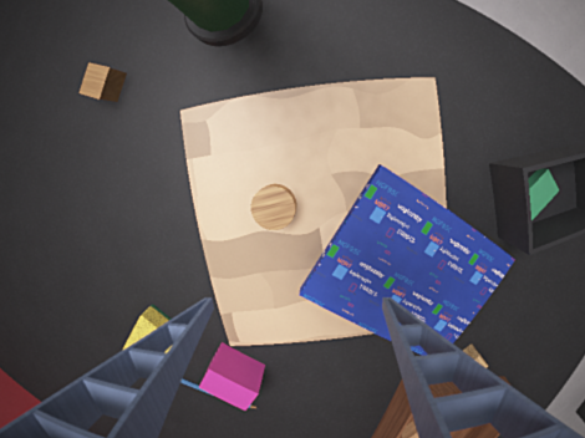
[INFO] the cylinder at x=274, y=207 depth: 32.9 cm
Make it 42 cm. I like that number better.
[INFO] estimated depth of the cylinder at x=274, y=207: 32.9 cm
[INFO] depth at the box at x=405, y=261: 32.8 cm
